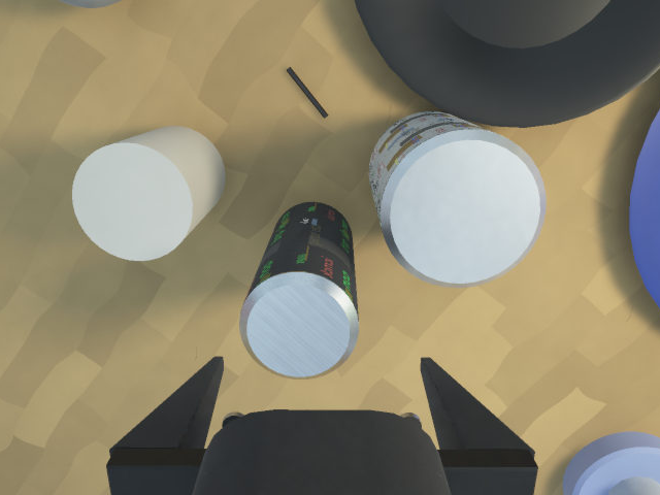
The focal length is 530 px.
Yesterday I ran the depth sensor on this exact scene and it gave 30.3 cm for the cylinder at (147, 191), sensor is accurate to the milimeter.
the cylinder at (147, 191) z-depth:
30.3 cm
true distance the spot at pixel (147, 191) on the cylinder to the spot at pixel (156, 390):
22.3 cm
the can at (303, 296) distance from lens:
25.6 cm
